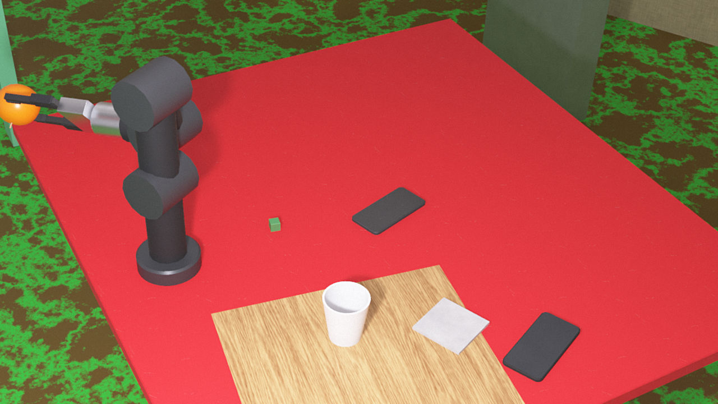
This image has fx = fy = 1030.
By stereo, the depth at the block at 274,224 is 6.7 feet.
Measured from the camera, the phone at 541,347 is 6 feet away.
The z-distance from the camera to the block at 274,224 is 6.7 feet.
